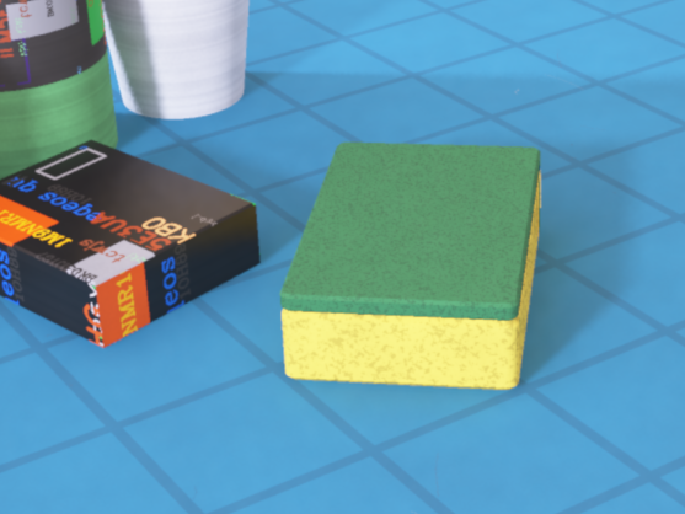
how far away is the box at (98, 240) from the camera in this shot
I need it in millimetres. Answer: 568 mm
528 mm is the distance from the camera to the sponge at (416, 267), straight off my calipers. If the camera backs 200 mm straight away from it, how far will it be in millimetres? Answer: 728 mm
